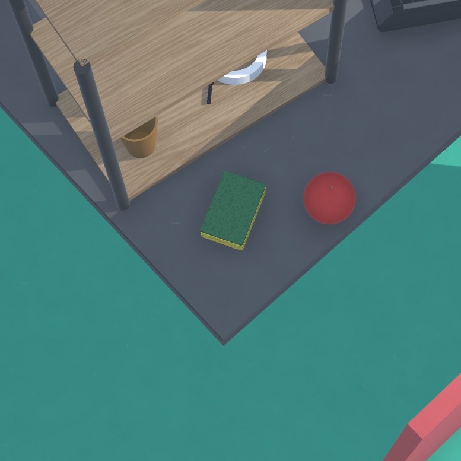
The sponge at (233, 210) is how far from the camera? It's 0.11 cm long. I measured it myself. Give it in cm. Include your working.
0.11 cm can't be right, so I'll go by the picture.
True size ~ 10.9 cm
Endpoints: (220, 242), (245, 177)
Size in pixels = sqrt((245 - 220)**2 + (242 - 177)**2) = 70 px
Focal length ~ 1130 px
Distance = focal length * true size / size in pixels = 1130 * 10.9 / 70 = 176.0 cm
